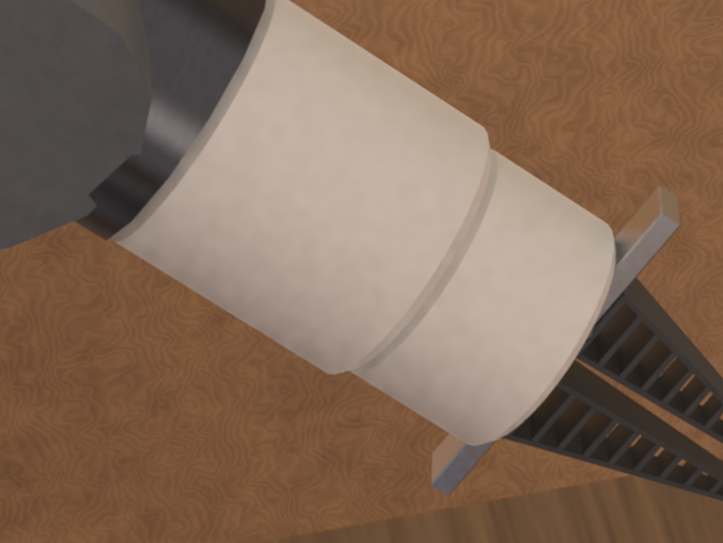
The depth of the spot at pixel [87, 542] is 148 cm.
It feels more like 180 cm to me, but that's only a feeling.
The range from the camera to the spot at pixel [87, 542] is 148 cm.
